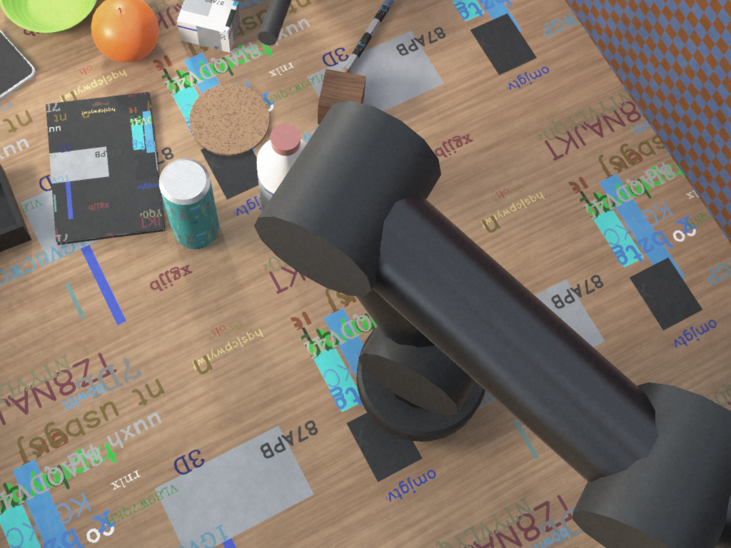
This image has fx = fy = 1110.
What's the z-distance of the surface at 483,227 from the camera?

1292 mm.

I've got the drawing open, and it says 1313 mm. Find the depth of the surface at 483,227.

1313 mm.

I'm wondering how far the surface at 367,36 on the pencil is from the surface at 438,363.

529 mm.

